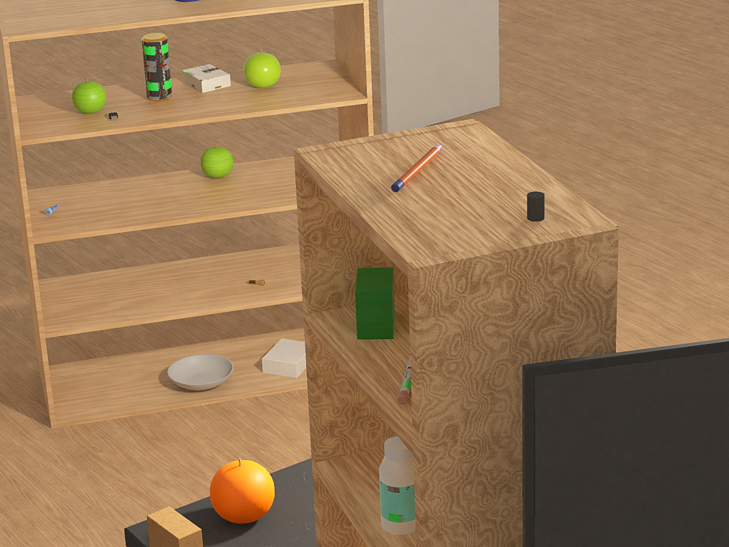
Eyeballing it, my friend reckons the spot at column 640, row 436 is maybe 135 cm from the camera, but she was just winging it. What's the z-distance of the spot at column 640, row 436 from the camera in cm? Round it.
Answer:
The camera sees the spot at column 640, row 436 at a depth of 161 cm.
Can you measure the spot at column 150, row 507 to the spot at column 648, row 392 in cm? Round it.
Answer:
The spot at column 150, row 507 and the spot at column 648, row 392 are 213 cm apart.
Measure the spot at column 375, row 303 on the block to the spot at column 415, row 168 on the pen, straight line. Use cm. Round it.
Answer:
The spot at column 375, row 303 on the block and the spot at column 415, row 168 on the pen are 16 cm apart.
